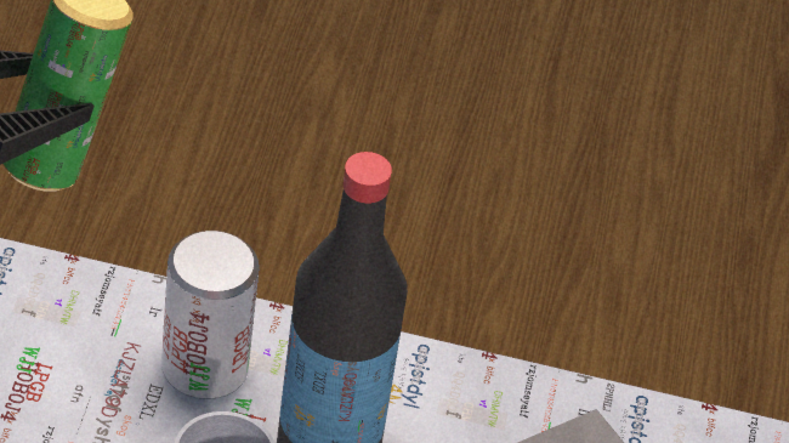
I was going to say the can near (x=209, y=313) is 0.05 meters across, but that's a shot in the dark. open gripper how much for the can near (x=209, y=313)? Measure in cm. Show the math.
Depth ≈ 181.3 cm
Opposite edges: (164, 311), (252, 317)
Apparent size = √((252 − 164)² + (317 − 311)²) = 88 px
Focal length ≈ 2500 px
Physical size = depth × apparent size / focal length = 181.3 × 88 / 2500 = 6.4 cm
